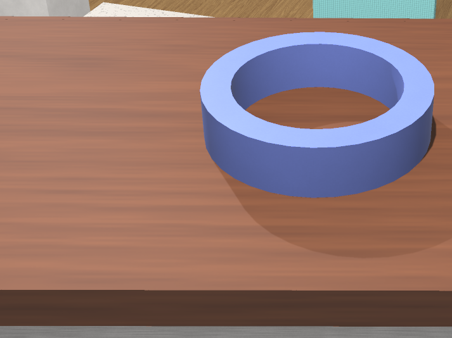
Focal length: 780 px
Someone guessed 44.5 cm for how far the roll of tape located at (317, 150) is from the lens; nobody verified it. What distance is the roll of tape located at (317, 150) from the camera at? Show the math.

Actual span ≈ 9.6 cm
Opposite edges: (202, 114), (432, 114)
Span in the image = 432 - 202 = 230 px
Distance = focal length · actual span / span in the image = 780 · 9.6 / 230 = 32.6 cm
